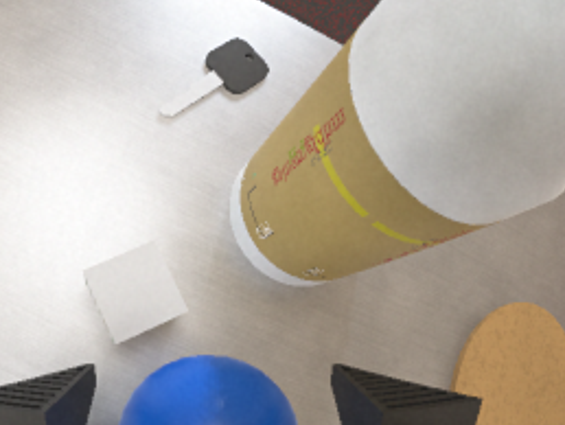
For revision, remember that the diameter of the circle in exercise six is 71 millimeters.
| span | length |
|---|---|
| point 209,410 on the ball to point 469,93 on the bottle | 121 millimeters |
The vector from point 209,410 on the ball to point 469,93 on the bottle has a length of 121 millimeters.
